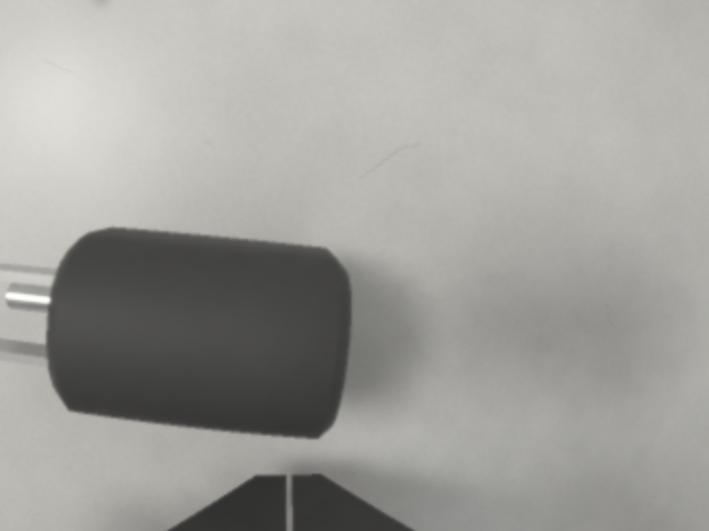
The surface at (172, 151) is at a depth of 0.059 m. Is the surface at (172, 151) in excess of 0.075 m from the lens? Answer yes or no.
no

